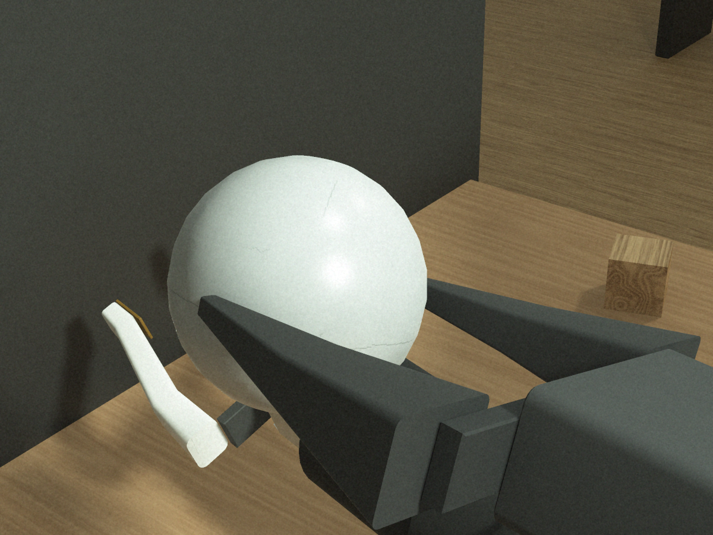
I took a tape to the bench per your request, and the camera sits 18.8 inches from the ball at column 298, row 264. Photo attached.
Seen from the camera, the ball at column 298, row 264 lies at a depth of 18.8 inches.
